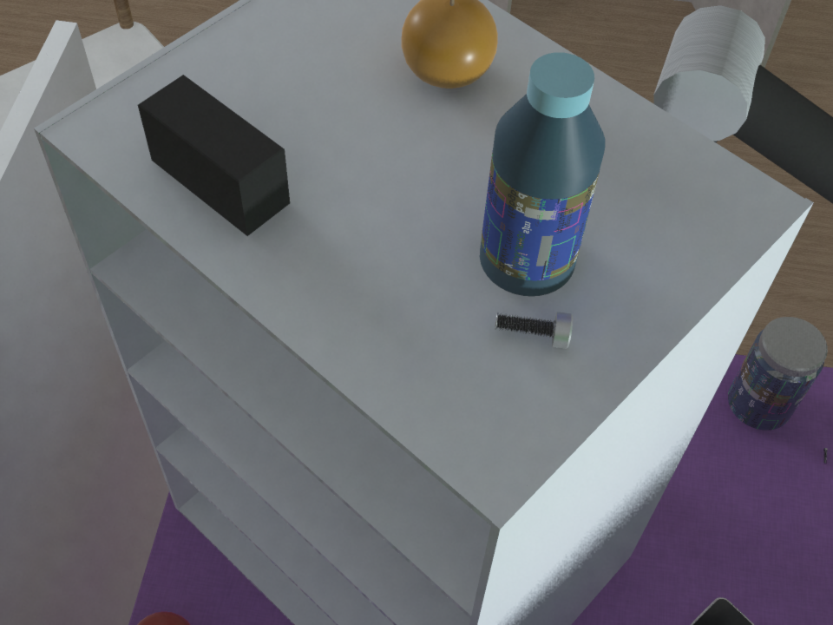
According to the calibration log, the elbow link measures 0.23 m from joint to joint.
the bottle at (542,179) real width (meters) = 0.053
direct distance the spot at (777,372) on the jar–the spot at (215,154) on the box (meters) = 0.721
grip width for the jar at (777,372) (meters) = 0.069
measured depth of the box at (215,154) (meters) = 0.588
